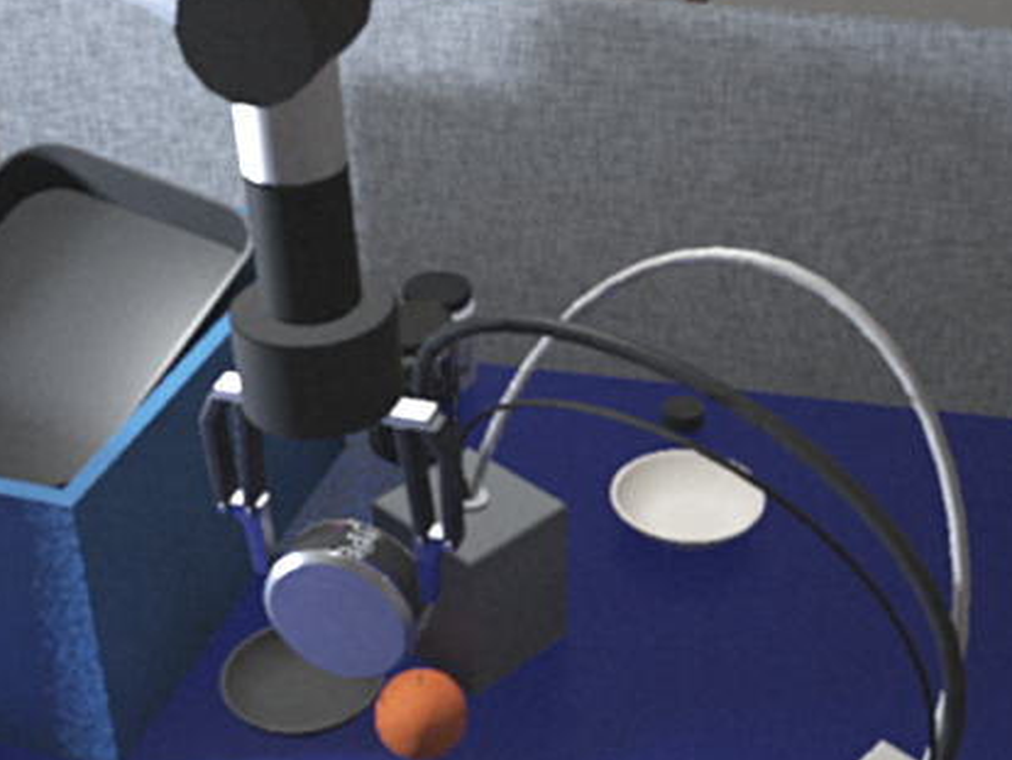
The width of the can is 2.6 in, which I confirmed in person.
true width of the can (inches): 2.6
